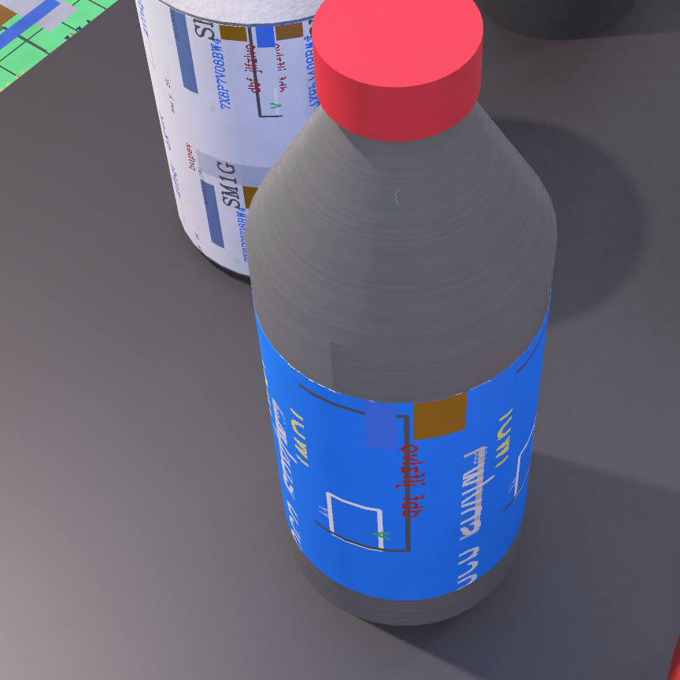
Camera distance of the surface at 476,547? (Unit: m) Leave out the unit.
0.344
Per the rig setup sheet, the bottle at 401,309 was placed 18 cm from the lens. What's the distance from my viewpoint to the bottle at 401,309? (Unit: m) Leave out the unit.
0.18
